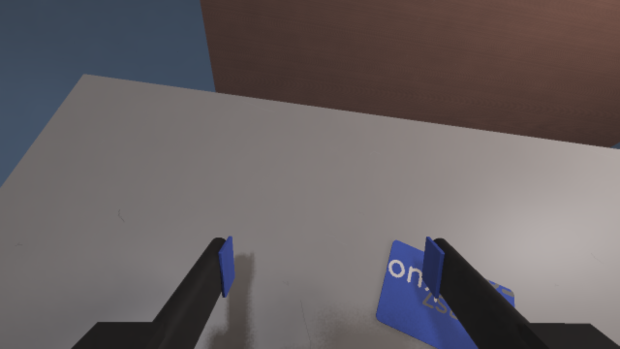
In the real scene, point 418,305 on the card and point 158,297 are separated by 15 cm, point to point.
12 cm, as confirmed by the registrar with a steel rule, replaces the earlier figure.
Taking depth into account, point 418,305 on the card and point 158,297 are 12 cm apart.
